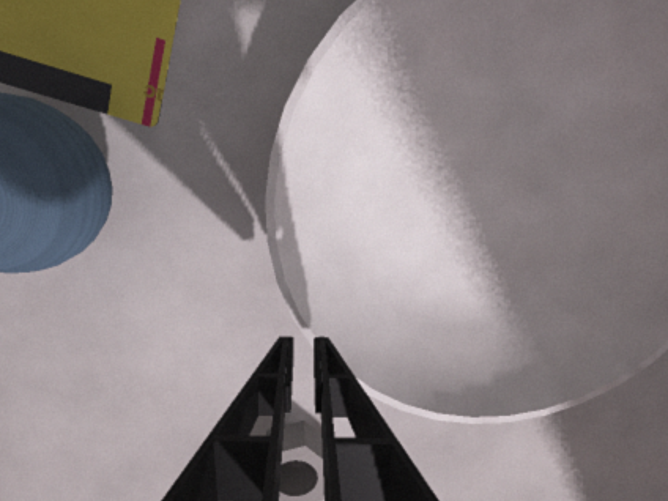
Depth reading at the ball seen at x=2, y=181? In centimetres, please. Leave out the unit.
9.9
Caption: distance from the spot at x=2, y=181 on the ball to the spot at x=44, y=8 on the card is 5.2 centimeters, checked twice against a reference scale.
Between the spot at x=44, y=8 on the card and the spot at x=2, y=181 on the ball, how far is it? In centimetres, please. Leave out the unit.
5.2
